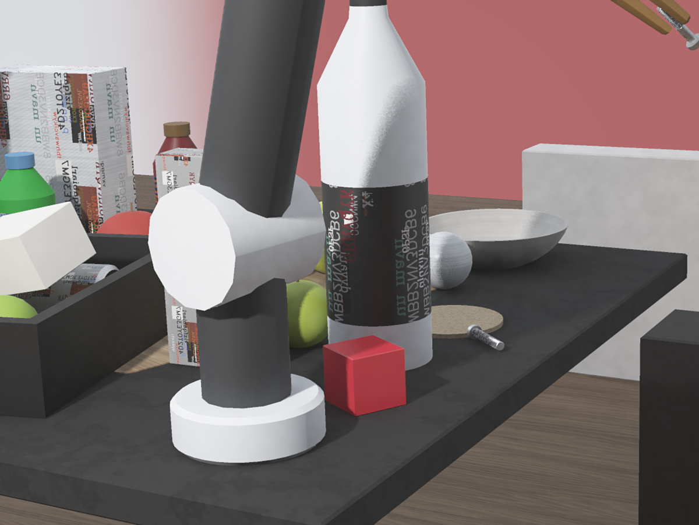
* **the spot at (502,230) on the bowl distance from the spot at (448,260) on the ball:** 21 cm.
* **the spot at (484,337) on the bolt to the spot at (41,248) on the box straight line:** 38.3 cm.
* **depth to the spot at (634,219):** 368.1 cm.
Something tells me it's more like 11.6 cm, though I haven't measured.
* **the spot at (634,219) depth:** 368.1 cm.
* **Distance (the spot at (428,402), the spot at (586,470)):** 217.6 cm.
